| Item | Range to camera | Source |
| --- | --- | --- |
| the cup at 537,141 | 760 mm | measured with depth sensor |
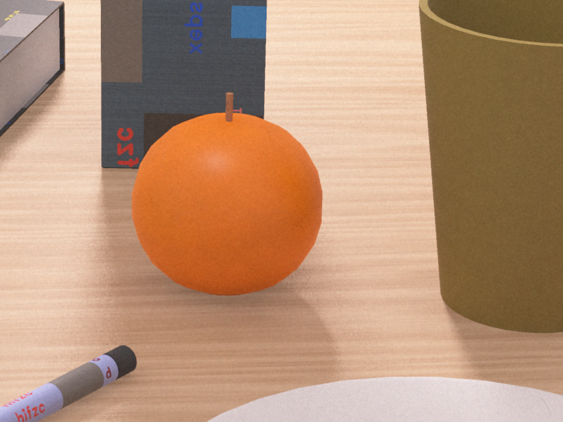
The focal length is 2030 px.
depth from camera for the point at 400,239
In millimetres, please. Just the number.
886
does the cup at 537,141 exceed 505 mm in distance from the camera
yes
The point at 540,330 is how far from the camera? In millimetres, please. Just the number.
800
